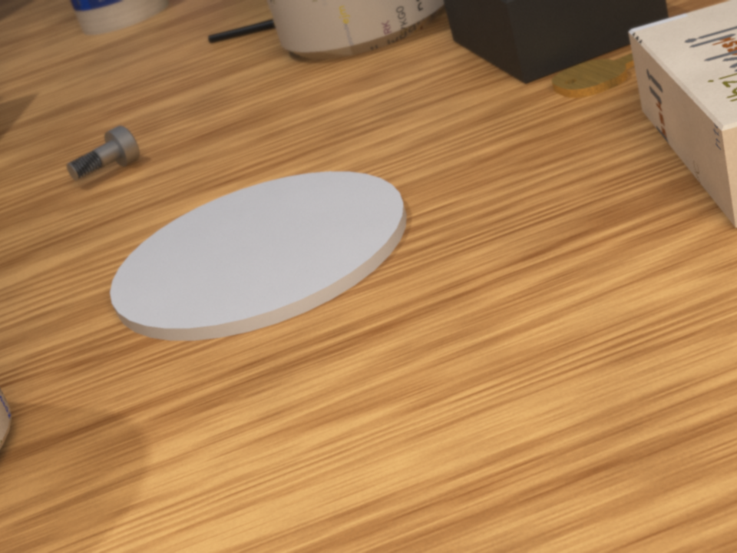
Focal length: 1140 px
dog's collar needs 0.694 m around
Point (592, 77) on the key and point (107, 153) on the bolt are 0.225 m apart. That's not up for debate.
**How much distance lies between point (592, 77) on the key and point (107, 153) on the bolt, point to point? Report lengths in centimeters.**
22.5 centimeters

